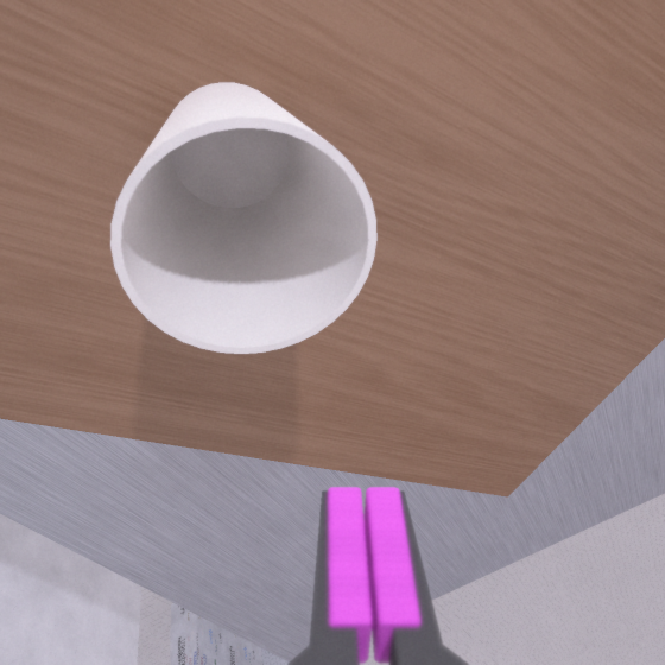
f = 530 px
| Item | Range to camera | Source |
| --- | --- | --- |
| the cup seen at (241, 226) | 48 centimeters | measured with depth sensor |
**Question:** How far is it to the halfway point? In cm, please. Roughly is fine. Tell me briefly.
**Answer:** That would be 24 centimeters.

